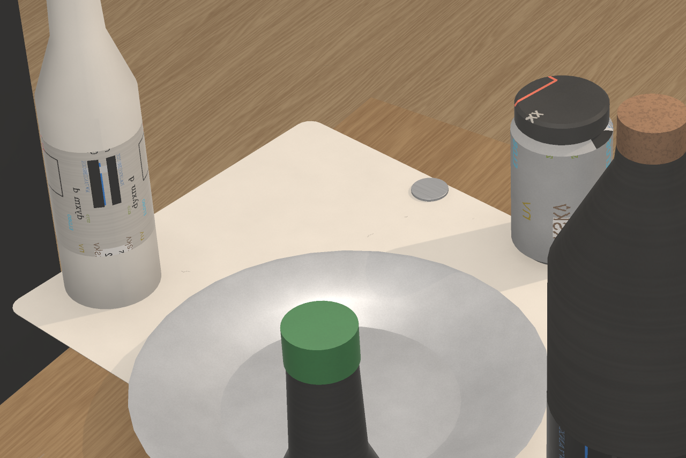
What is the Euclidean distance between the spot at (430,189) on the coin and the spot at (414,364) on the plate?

roughly 0.2 m

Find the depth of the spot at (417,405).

roughly 1.3 m

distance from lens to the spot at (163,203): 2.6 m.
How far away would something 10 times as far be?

26 m

